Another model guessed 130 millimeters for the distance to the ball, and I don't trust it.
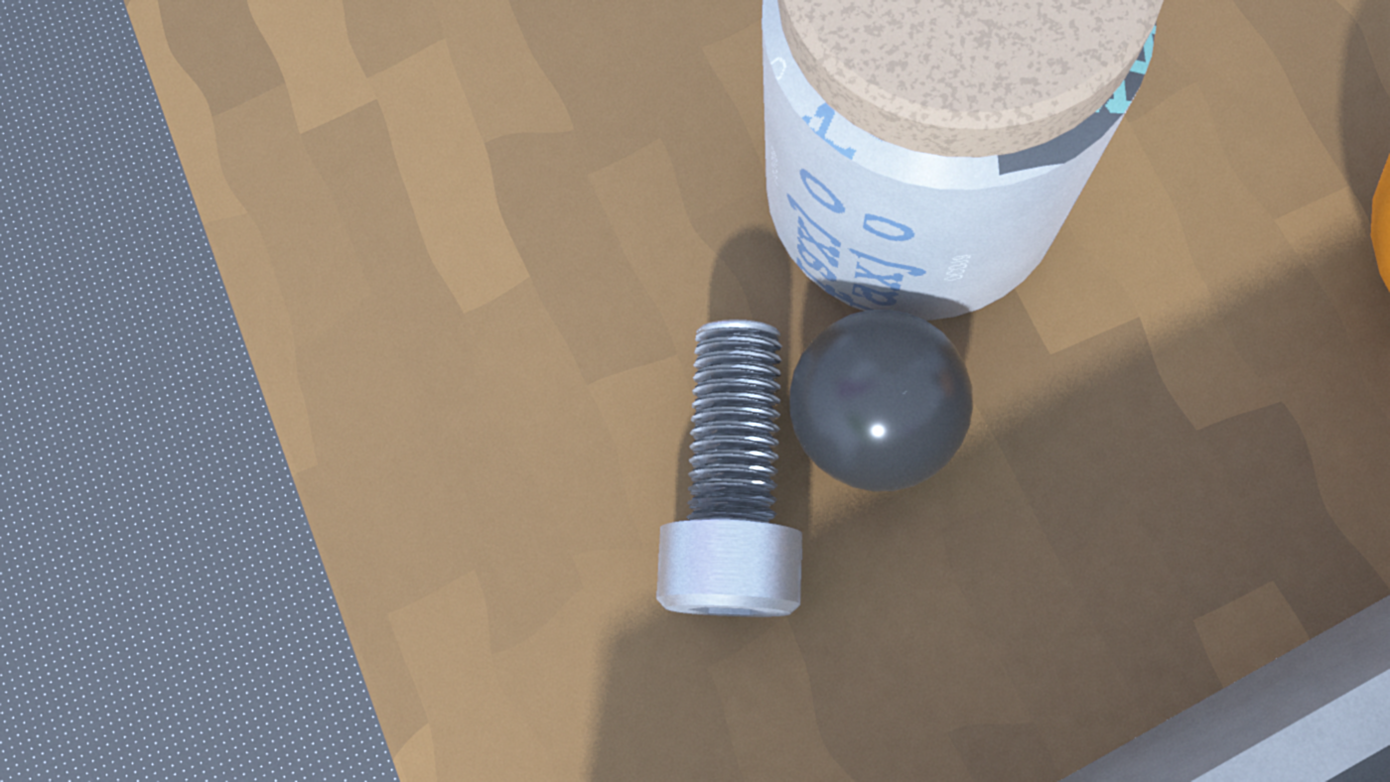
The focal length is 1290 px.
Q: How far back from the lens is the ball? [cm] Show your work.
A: Real size ~ 3.8 cm
Edges: (789, 400), (972, 400)
Size in pixels = 972 - 789 = 183 px
Depth = focal length * real size / size in pixels = 1290 * 3.8 / 183 = 26.8 cm
